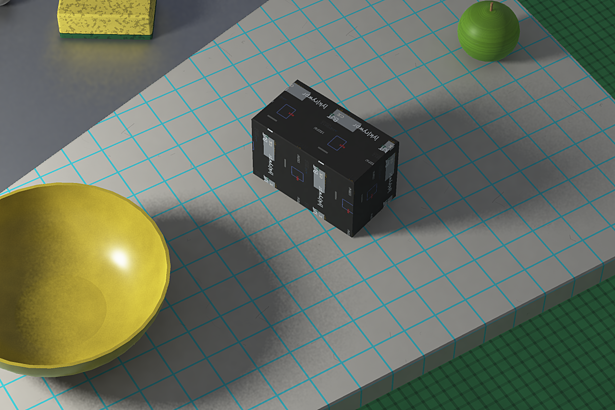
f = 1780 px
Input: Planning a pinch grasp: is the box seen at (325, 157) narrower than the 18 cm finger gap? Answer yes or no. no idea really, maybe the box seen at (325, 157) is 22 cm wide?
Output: Yes
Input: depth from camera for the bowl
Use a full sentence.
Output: In camera coordinates, the bowl has a depth of 158 cm.
